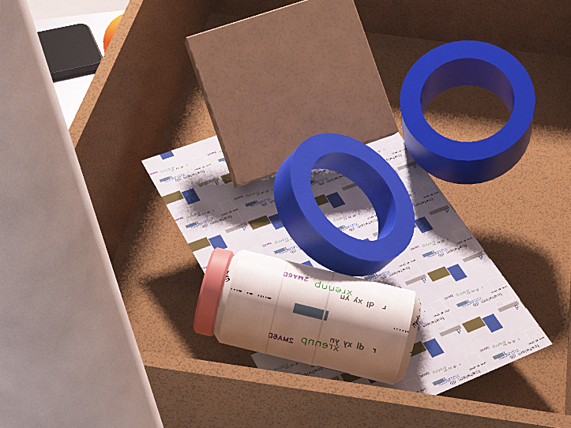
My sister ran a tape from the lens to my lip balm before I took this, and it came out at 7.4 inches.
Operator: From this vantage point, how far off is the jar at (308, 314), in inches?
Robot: Around 35.8 inches.
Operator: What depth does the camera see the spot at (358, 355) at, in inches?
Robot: Looks like 35.9 inches.
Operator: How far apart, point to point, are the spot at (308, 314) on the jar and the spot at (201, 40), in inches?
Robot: Straight line: 10.4 inches.
